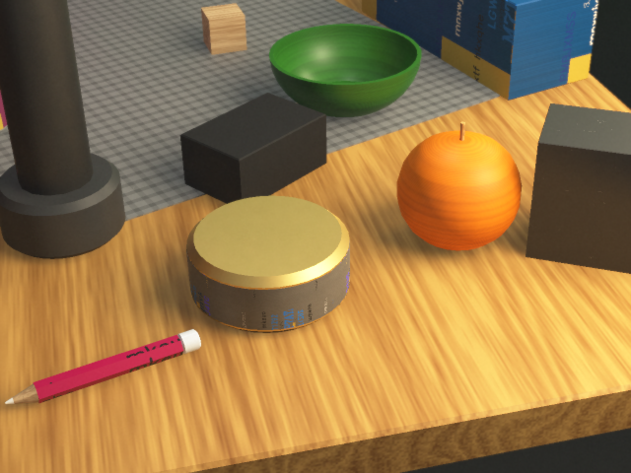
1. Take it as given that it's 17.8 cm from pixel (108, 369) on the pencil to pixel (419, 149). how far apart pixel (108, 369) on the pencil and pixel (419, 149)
17.8 cm
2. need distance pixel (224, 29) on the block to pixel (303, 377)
34.5 cm
